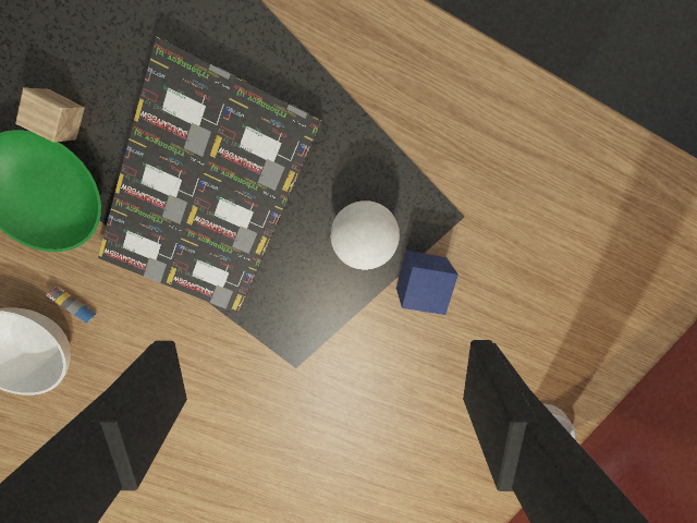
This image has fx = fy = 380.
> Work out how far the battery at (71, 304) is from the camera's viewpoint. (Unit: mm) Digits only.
422
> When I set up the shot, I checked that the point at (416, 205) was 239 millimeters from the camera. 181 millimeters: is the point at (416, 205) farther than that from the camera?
yes
